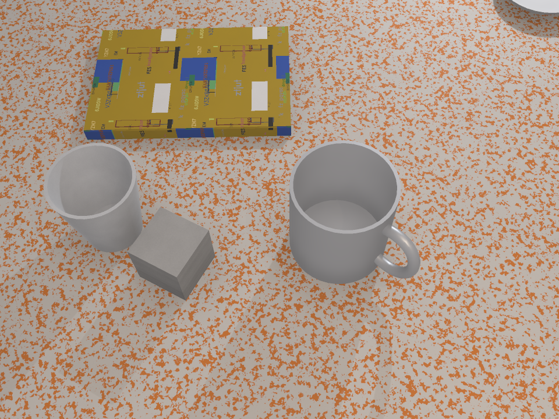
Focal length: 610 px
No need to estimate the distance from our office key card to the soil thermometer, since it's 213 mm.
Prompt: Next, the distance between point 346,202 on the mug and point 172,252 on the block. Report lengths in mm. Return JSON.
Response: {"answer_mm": 174}

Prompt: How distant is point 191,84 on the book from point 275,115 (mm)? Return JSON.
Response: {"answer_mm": 99}

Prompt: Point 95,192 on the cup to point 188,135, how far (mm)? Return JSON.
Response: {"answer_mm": 114}

